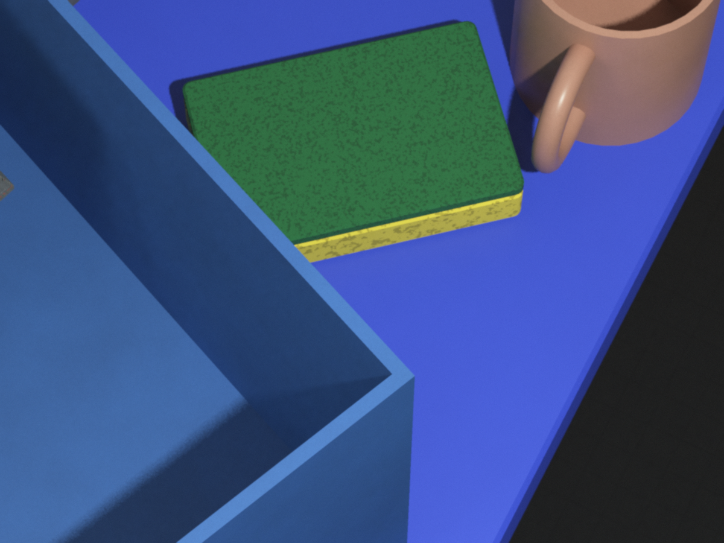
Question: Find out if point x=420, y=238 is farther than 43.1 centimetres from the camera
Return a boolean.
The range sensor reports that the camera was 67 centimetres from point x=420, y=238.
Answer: true

